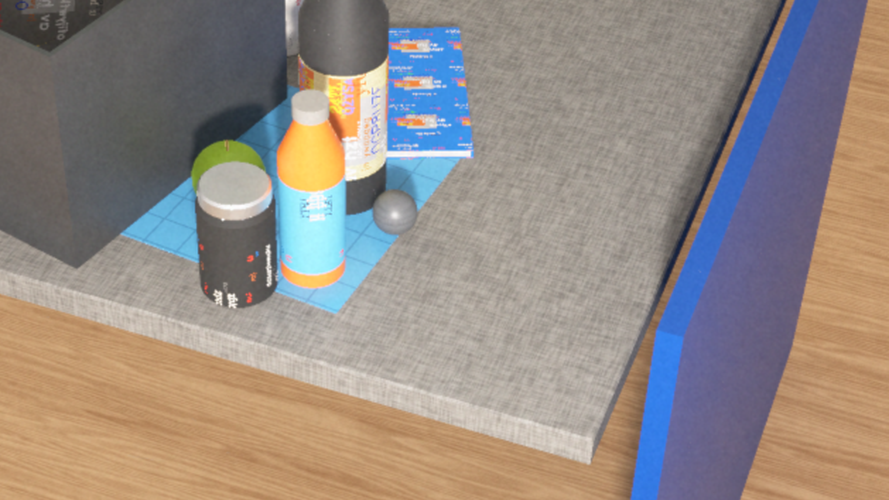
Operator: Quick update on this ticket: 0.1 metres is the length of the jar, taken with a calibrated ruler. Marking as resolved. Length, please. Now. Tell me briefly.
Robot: Based on your figure, 0.1 metres.
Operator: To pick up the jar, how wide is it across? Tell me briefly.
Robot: 0.05 metres wide.
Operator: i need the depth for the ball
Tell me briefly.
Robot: It's 1.37 metres away.
